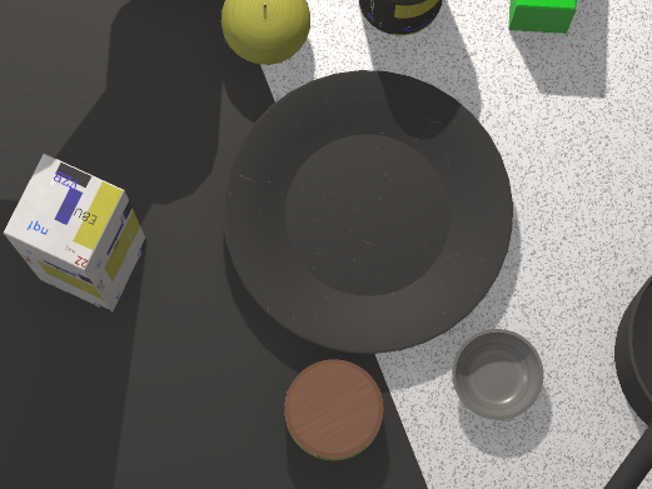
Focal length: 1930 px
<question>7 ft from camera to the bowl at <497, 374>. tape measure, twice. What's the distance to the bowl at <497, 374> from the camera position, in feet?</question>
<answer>7 ft</answer>
